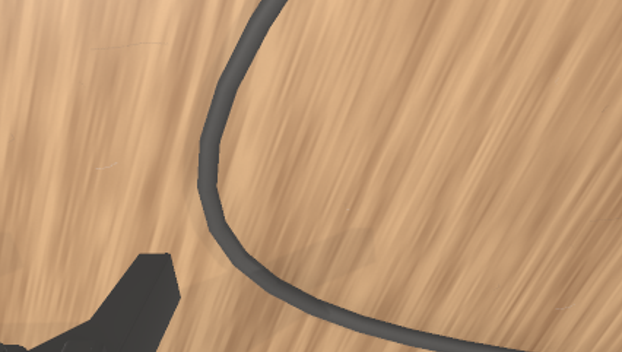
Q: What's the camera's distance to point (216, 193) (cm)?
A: Estimated at 18.7 cm.
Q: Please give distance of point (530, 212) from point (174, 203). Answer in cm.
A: Around 11 cm.
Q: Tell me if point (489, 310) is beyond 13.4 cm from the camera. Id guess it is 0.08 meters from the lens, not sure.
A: Yes
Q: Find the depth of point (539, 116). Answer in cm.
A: About 16.6 cm from the camera.
